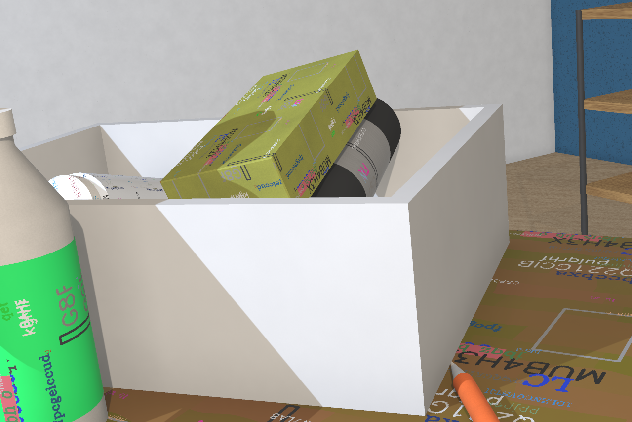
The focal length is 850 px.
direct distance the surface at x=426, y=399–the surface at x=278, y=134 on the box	7.5 inches
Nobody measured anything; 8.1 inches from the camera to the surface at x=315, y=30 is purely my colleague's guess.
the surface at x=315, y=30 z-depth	129.7 inches
